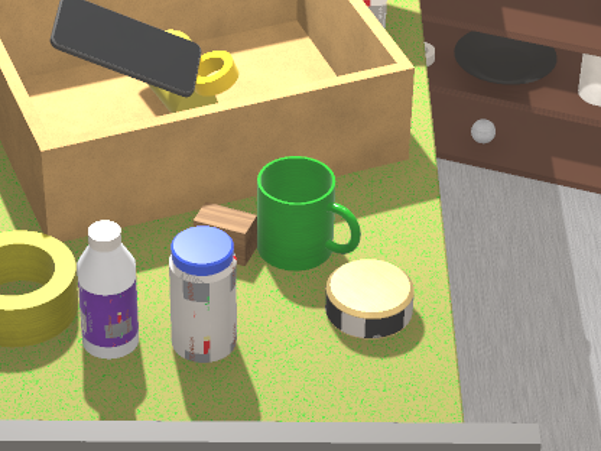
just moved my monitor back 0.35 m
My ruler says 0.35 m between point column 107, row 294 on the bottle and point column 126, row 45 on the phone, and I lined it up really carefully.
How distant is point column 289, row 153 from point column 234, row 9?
0.29 m
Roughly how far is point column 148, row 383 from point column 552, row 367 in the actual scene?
1.51 m
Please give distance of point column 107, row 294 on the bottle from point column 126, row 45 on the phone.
0.35 m
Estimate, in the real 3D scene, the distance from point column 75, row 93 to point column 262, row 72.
0.21 m
